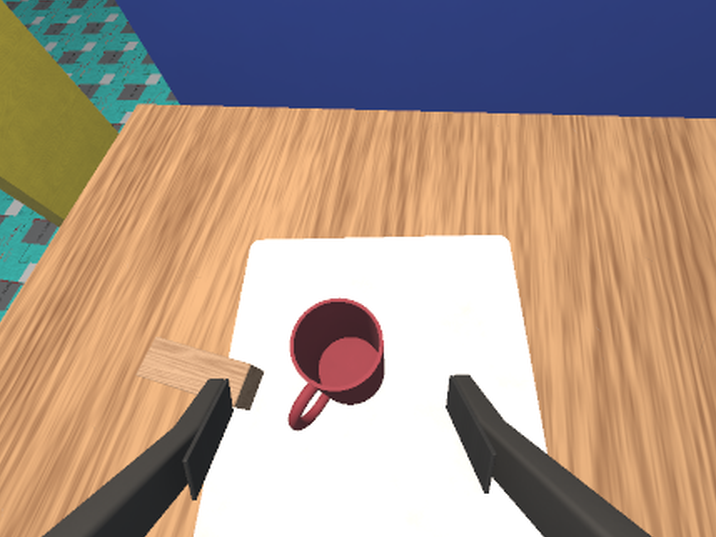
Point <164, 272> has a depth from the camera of 41 cm.
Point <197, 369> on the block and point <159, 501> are 25 cm apart.
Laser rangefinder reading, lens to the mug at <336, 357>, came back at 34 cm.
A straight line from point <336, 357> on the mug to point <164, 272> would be 25 cm long.
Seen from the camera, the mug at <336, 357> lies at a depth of 34 cm.
